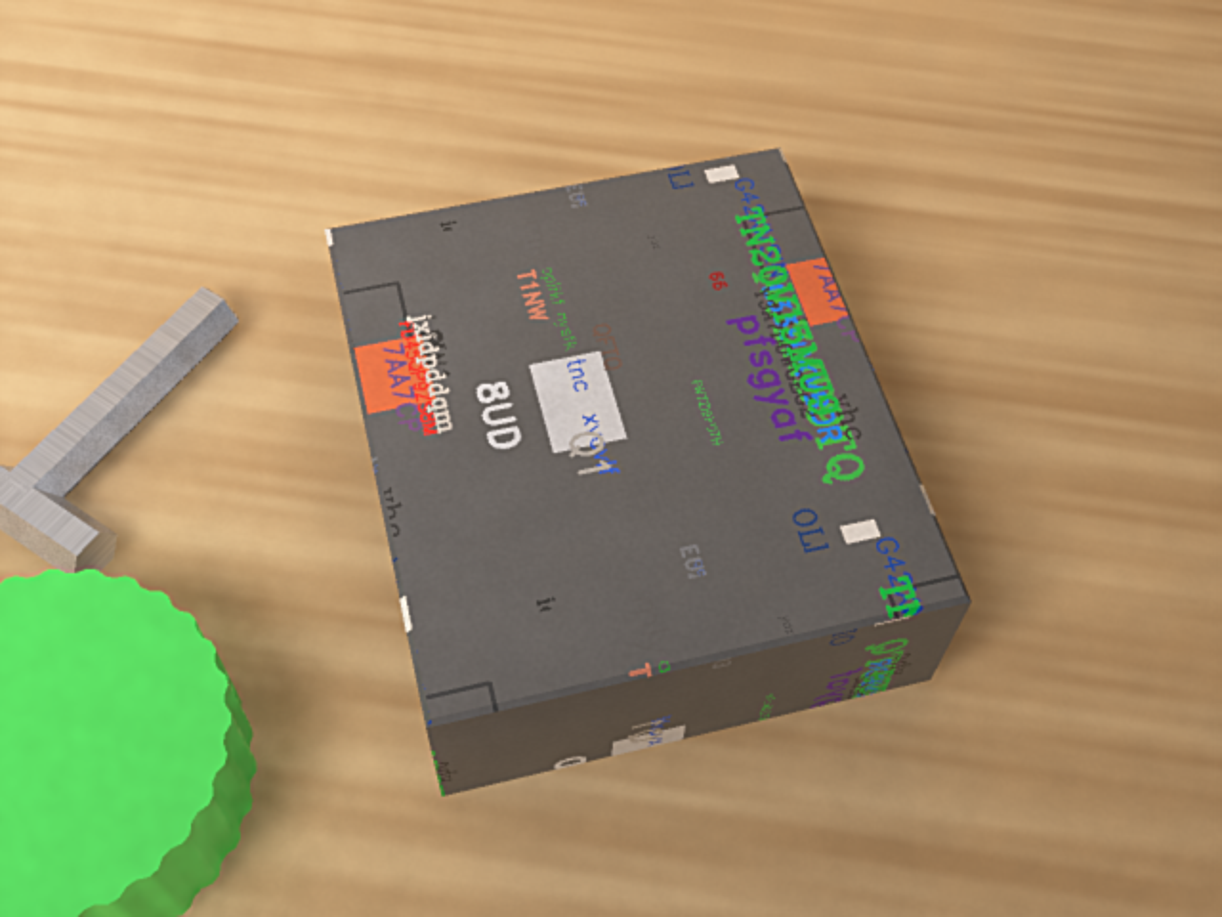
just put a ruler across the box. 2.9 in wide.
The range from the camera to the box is 8.2 in.
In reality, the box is 2.9 in wide.
